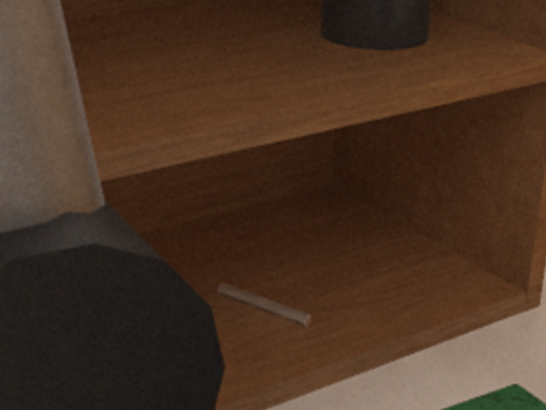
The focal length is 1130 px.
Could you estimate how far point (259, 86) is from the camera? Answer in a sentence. The depth is 22.8 in.
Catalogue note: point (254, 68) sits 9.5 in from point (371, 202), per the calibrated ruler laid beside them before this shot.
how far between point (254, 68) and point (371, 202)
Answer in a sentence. You said it's 9.5 in.
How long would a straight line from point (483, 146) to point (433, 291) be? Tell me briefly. 3.8 in
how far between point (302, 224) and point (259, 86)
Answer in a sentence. It comes to 9 in.
